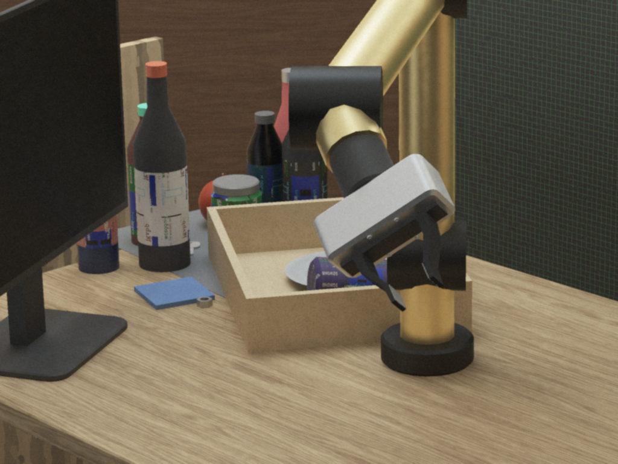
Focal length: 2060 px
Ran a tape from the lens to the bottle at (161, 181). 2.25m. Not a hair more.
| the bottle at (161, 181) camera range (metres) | 2.25 |
